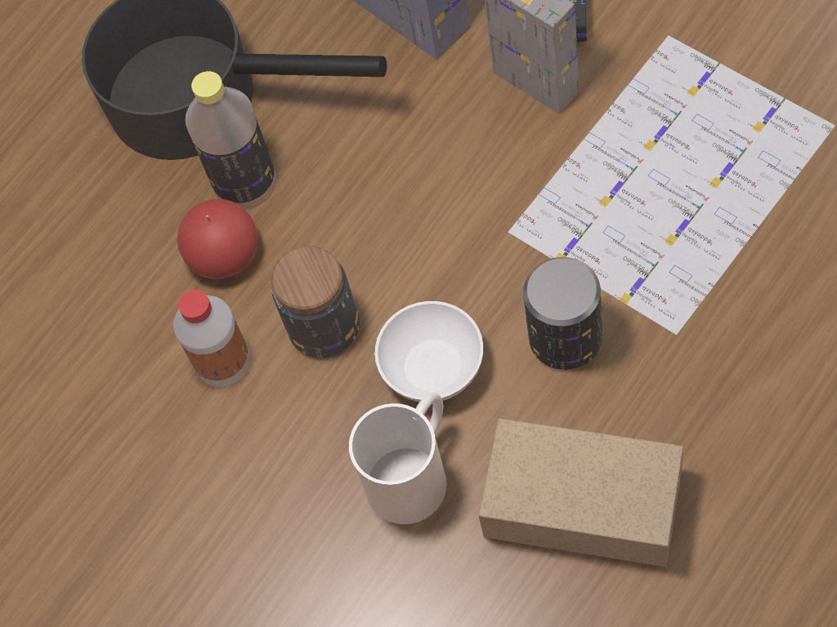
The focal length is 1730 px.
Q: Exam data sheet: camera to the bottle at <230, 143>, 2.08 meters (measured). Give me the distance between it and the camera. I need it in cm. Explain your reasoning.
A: Distance = 208.0 cm (given)
No estimate is needed, so the answer is 208.0 cm.
